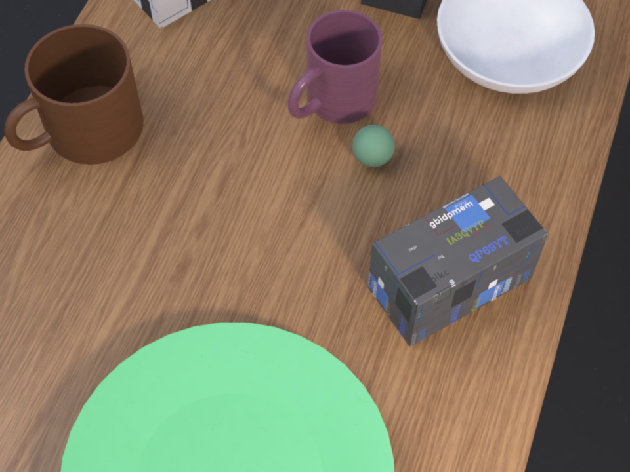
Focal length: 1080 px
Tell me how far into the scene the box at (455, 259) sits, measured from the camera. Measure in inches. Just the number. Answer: 33.5
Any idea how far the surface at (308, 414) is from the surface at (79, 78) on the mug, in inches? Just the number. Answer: 15.6
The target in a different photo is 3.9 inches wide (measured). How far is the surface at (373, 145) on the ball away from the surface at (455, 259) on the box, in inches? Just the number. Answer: 6.2
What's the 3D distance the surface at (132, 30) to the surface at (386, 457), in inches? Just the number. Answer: 20
